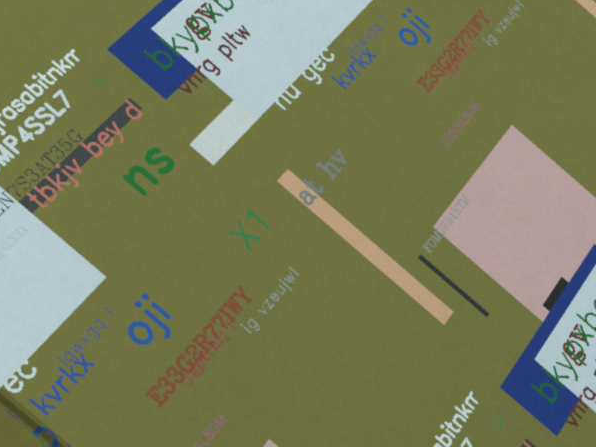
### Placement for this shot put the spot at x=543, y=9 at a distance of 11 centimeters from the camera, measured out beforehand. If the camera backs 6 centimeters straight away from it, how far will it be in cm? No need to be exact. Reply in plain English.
That would be 17 centimeters.

